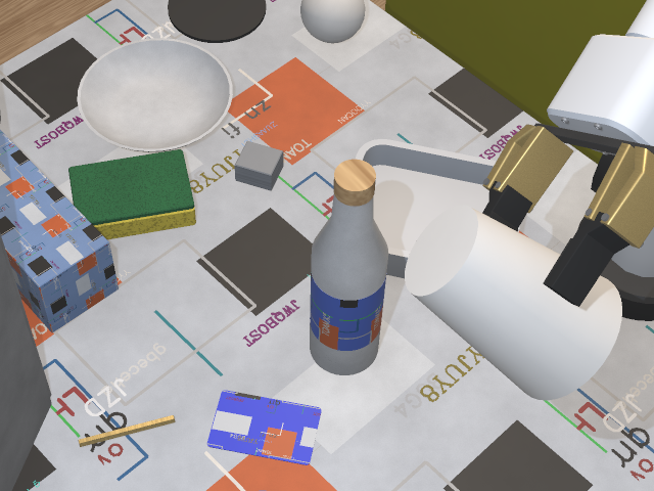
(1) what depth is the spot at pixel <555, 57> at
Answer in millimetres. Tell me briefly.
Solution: The spot at pixel <555, 57> sits 1543 millimetres from the camera.
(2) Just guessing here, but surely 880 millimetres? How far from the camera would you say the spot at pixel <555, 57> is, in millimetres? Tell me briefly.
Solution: Relative to the camera, the spot at pixel <555, 57> sits at a depth of 1543 millimetres.
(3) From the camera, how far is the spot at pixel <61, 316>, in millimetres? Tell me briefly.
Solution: In camera coordinates, the spot at pixel <61, 316> has a depth of 1058 millimetres.
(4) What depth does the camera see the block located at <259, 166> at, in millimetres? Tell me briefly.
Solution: The block located at <259, 166> is at a depth of 1150 millimetres.
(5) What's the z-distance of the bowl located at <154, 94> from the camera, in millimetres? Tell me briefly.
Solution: The camera sees the bowl located at <154, 94> at a depth of 1229 millimetres.
